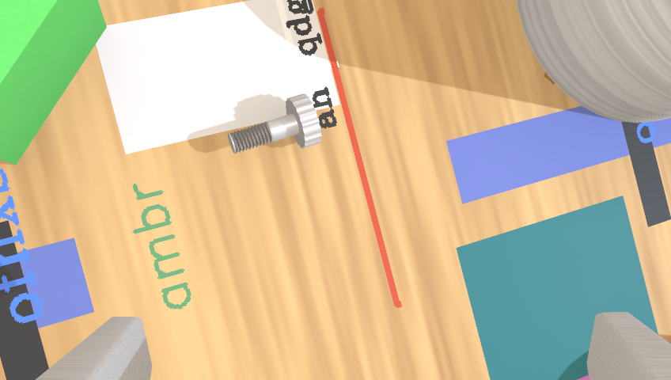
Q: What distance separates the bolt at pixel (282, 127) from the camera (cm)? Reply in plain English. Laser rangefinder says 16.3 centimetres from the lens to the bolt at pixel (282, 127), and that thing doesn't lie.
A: I'll go with the given 16.3 centimetres.
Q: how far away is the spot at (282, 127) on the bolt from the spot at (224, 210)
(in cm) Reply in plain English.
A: I get 2.8 centimetres.
